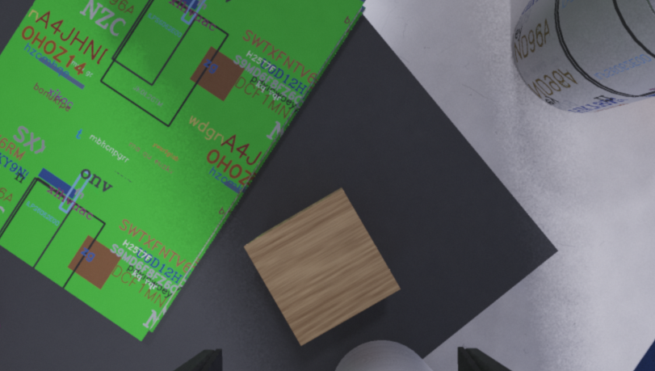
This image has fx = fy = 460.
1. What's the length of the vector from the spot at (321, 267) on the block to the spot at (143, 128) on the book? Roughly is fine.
approx. 12 cm
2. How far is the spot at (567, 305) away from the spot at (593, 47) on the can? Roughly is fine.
approx. 14 cm
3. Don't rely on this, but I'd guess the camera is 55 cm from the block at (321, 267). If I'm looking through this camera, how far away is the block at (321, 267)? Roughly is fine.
approx. 20 cm
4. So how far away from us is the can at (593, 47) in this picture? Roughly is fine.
approx. 18 cm
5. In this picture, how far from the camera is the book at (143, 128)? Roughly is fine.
approx. 24 cm
